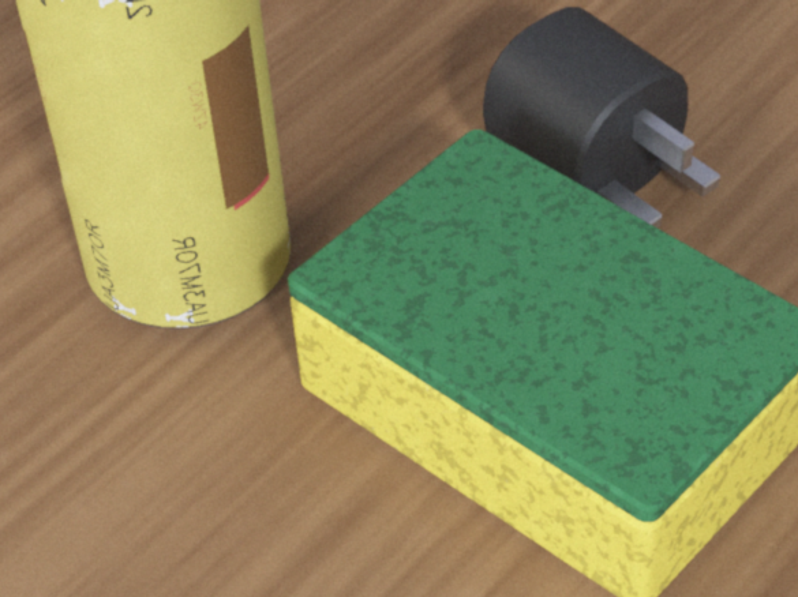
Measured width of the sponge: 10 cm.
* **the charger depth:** 61 cm
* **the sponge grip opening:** 10 cm
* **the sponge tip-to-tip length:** 15 cm
